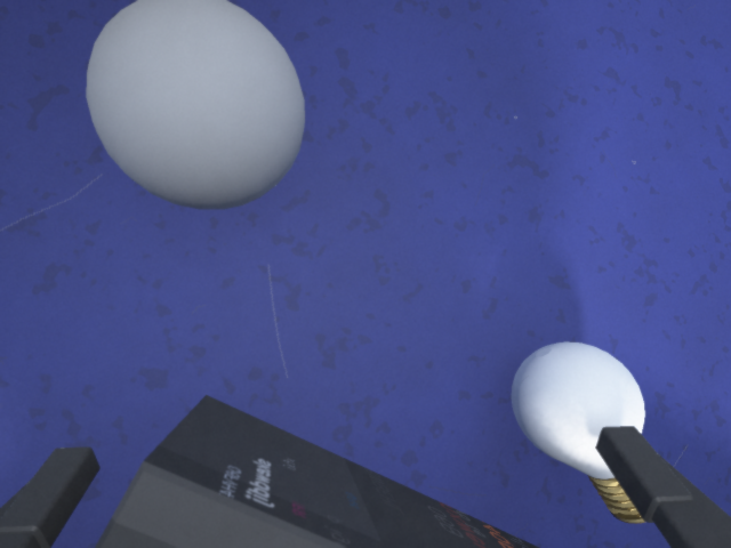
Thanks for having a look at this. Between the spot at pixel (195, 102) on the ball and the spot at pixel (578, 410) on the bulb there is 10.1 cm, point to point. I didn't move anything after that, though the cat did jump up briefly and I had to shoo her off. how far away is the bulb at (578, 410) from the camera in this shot roughly 9.3 cm
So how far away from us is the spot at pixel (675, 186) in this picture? roughly 14 cm
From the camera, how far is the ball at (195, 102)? roughly 6.9 cm
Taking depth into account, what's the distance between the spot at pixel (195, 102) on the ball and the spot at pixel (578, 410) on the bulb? 10.1 cm
